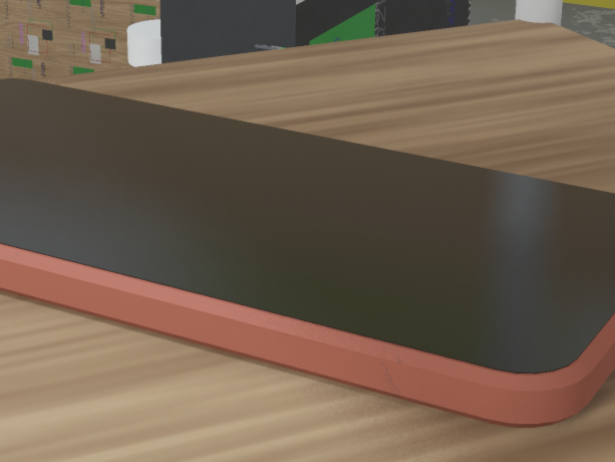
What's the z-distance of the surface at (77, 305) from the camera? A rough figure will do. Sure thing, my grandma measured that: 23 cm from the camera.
23 cm
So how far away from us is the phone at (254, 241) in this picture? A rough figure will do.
24 cm
